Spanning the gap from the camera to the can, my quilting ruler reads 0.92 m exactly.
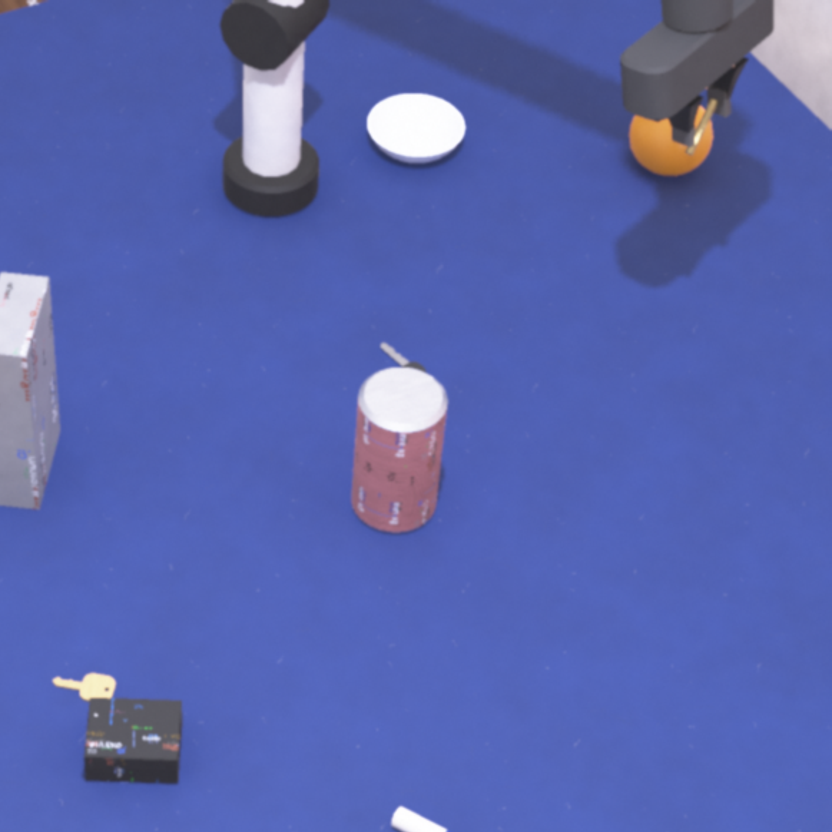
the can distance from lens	0.92 m
